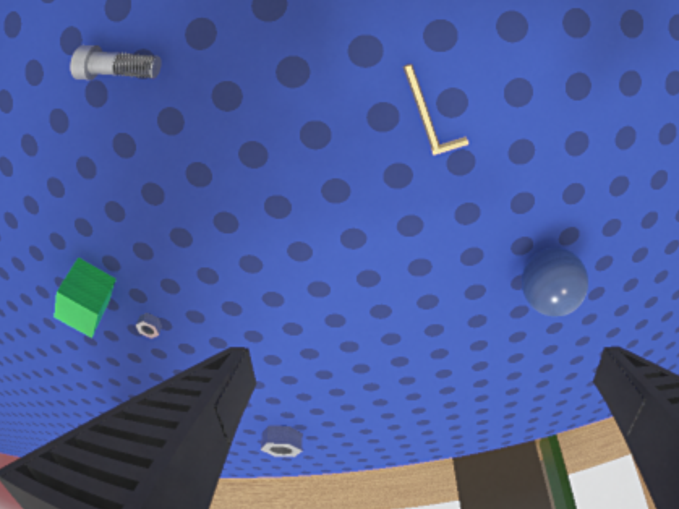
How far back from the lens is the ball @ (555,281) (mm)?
172 mm

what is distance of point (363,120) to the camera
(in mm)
157 mm

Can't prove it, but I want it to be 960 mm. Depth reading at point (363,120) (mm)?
157 mm

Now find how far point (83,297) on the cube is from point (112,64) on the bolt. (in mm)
141 mm

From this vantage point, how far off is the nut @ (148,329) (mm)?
249 mm

